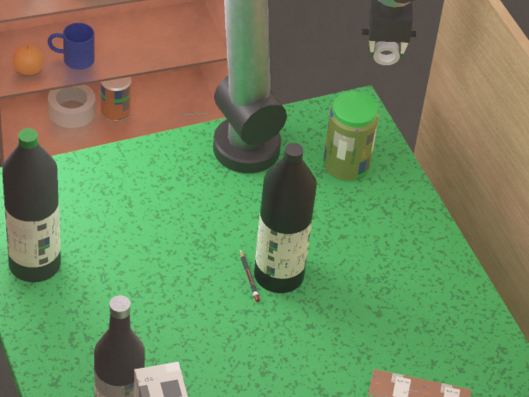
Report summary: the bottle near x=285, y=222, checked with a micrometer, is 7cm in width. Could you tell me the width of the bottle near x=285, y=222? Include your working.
True size ≈ 7.0 cm (as stated)
There's nothing to calculate: the width is 7.0 cm.
